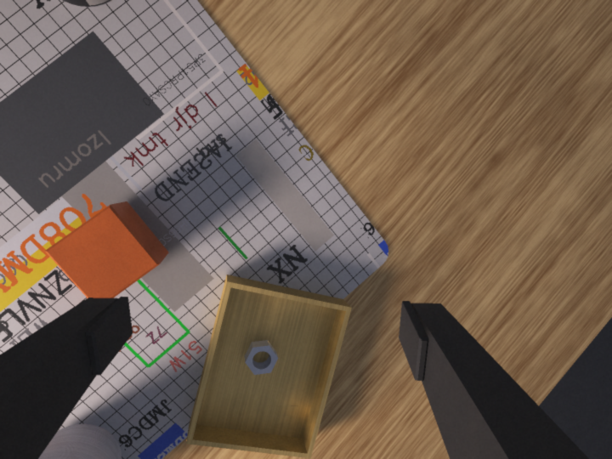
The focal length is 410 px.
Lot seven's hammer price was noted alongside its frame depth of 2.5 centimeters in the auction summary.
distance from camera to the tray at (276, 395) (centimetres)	28.9
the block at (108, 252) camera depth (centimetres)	22
